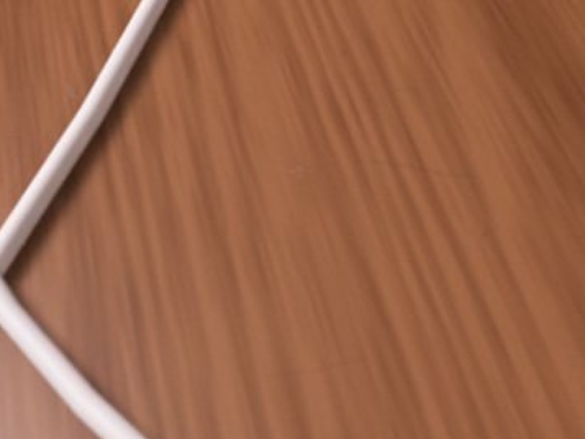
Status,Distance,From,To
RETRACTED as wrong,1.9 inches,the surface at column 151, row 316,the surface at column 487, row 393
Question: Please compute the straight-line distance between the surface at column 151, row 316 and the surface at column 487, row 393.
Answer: Approximately 2.1 inches.

